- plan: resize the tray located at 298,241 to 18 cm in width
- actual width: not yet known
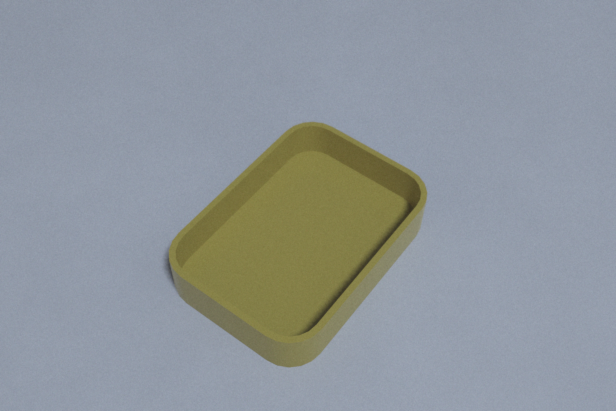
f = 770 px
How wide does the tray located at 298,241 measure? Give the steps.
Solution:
Depth ≈ 28.7 cm
Edge pixels: (221, 327), (368, 146)
Apparent size = √((368 - 221)² + (327 - 146)²) = 233 px
True size = depth × apparent size / focal length = 28.7 × 233 / 770 = 8.7 cm
